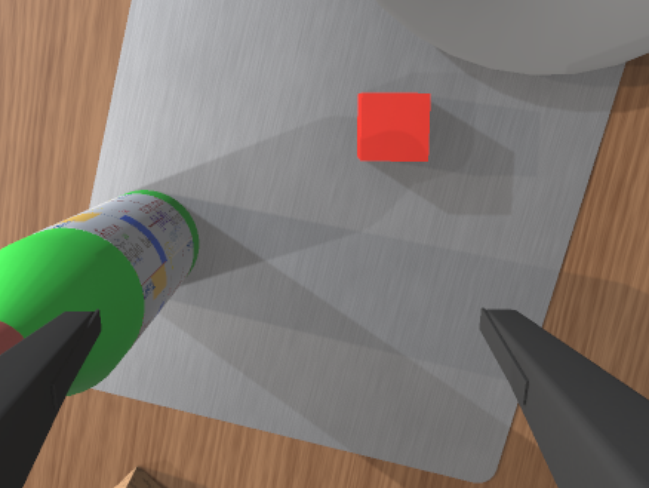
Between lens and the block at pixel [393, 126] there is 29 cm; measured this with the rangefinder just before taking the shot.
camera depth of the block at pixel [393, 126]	29 cm
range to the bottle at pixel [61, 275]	20 cm
